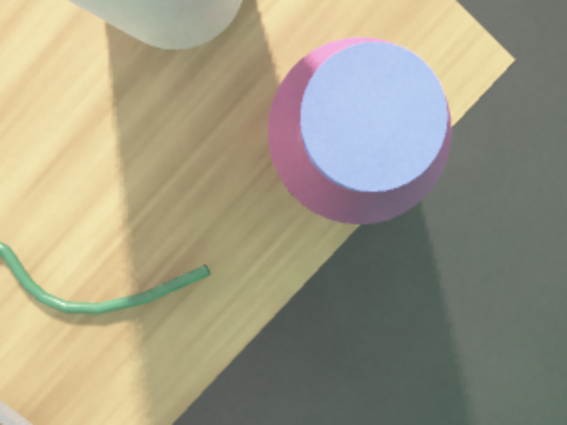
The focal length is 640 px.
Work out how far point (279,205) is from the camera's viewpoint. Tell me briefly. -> The camera sees point (279,205) at a depth of 22.8 centimetres.
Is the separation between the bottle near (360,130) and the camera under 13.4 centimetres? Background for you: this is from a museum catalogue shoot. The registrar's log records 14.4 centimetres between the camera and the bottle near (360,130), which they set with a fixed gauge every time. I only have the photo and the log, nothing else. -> No.
